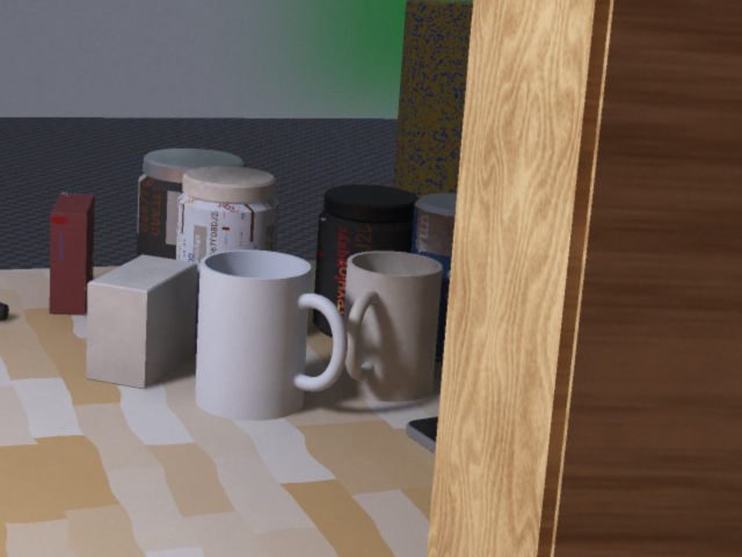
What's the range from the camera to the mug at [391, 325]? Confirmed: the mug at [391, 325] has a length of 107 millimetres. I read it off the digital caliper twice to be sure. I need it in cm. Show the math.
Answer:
True span = 10.7 cm (given)
Edges: (384, 401), (395, 252)
Apparent span = √((395 - 384)² + (401 - 252)²) = 149 px
Focal length ≈ 1530 px
Depth = focal length × true span / apparent span = 1530 × 10.7 / 149 = 109.9 cm
